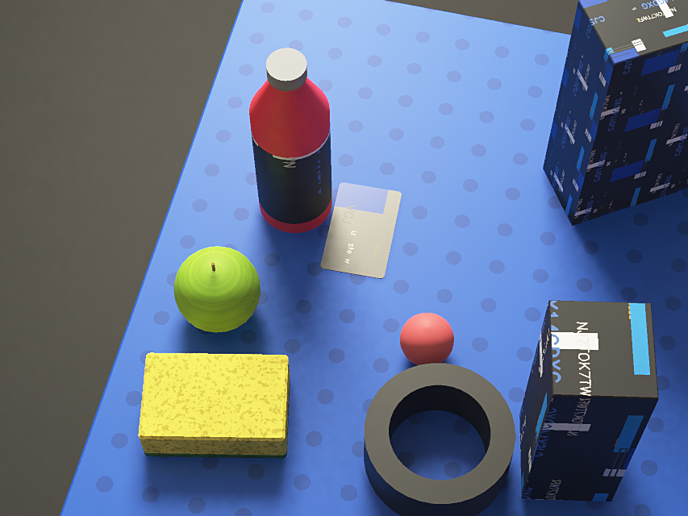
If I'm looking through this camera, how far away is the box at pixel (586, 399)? 36.2 in
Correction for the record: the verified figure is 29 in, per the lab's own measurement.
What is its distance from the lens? 29 in
